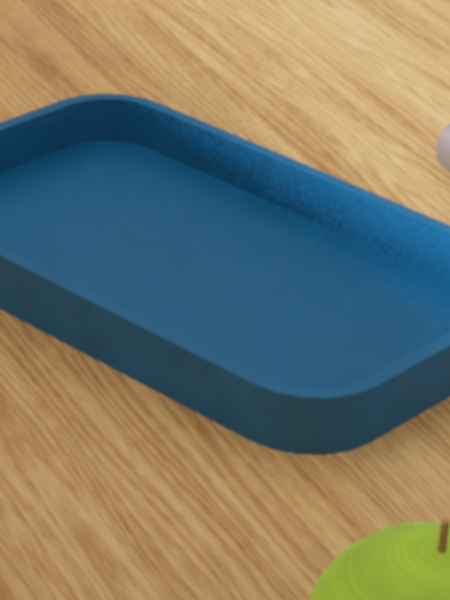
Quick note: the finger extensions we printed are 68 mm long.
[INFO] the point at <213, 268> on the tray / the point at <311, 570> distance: 211 mm.
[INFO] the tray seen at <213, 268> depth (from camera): 940 mm.
